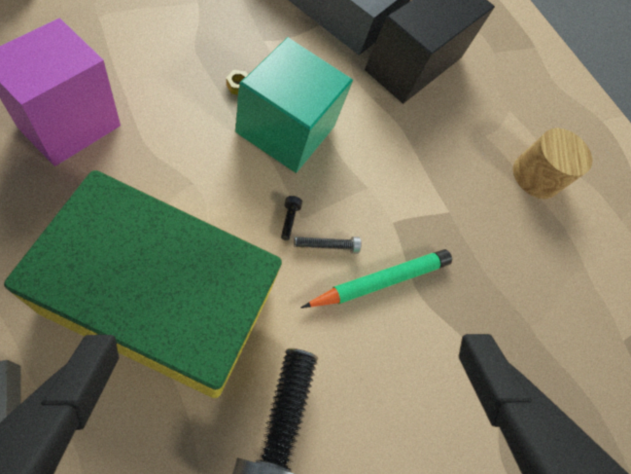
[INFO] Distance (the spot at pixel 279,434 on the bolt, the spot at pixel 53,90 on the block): 17.7 centimetres
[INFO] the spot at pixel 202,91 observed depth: 27.9 centimetres
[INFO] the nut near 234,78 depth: 28.5 centimetres
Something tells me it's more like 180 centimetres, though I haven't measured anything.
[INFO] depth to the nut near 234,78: 28.5 centimetres
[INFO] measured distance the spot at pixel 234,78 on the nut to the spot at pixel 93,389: 21.6 centimetres
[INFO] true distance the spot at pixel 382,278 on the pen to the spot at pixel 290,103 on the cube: 10 centimetres
